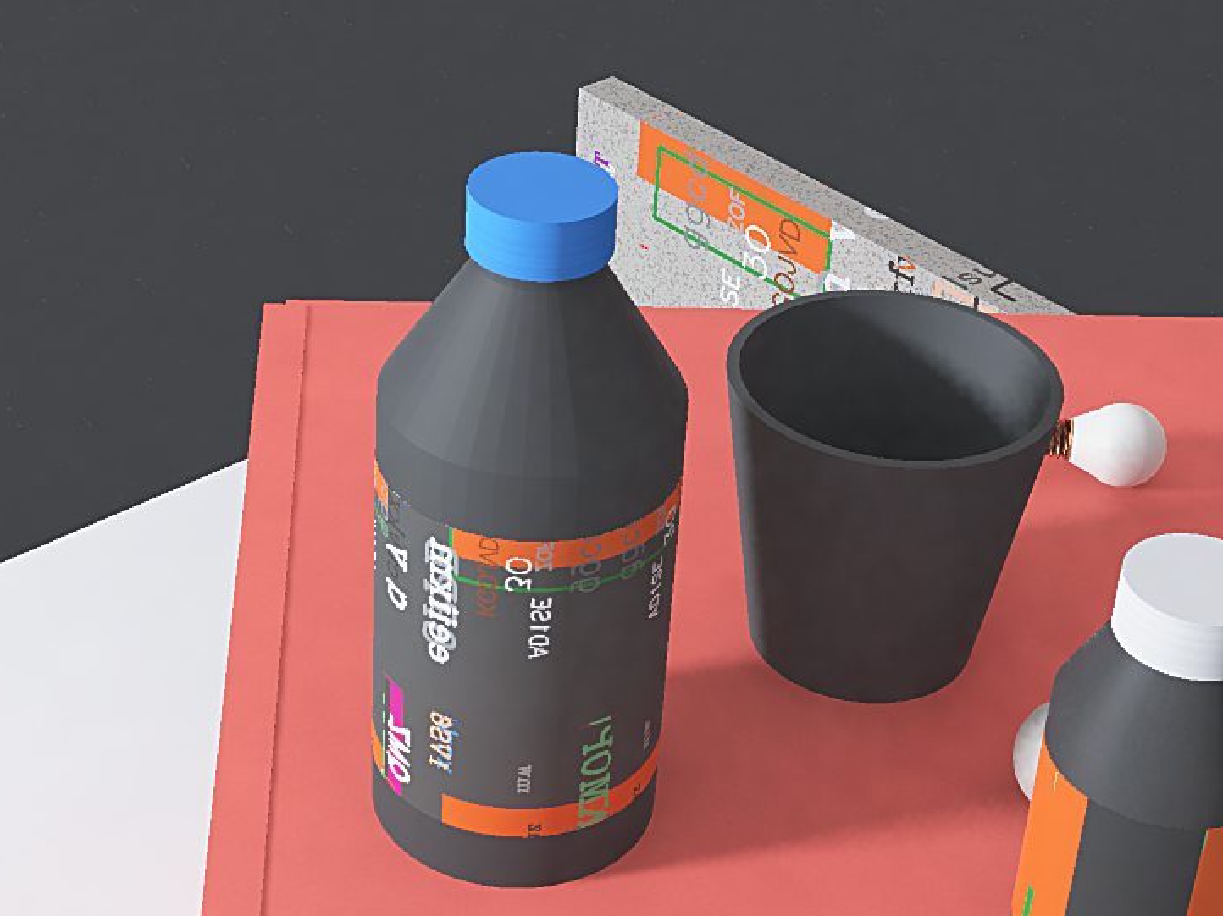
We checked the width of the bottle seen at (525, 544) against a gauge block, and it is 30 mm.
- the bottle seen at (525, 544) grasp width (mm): 30
